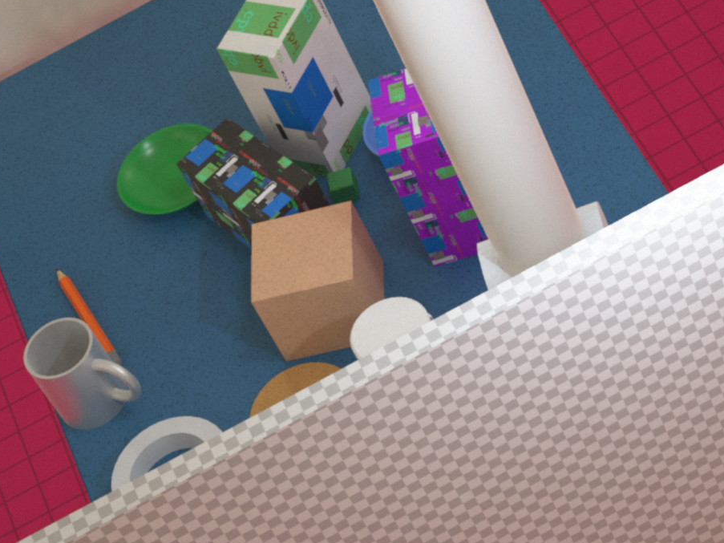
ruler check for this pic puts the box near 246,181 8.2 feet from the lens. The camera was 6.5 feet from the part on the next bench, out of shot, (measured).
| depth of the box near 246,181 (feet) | 8.2 |
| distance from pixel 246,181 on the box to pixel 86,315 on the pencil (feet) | 0.7 |
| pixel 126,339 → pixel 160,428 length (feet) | 0.5 |
